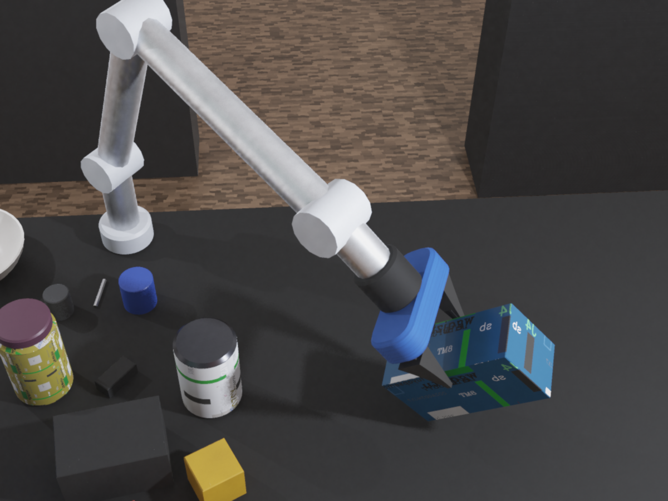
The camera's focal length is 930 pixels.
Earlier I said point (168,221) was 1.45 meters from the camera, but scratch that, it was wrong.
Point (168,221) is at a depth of 1.37 meters.
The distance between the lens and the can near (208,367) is 1.06 meters.
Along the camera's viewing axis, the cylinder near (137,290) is 1.21 meters out.
